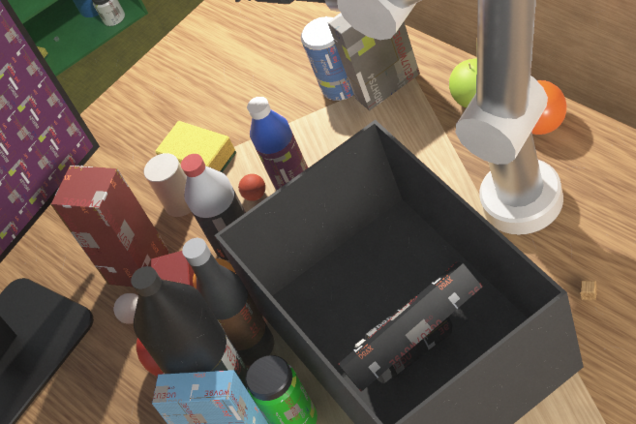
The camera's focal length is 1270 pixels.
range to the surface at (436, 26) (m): 2.24
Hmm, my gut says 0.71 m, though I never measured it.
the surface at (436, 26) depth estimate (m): 2.24
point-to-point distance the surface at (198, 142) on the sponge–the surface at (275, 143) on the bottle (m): 0.2
